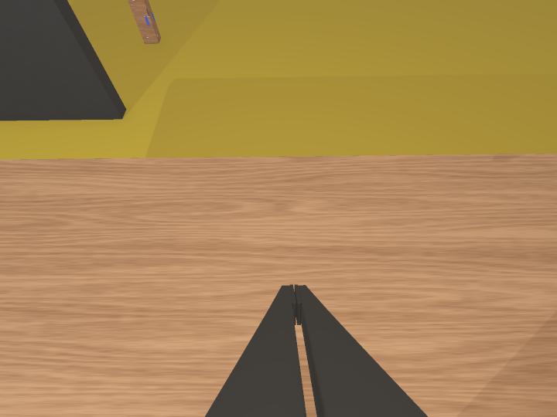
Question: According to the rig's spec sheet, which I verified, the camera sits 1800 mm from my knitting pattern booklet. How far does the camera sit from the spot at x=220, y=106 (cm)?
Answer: 189.4 cm

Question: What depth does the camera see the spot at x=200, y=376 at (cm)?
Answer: 25.9 cm

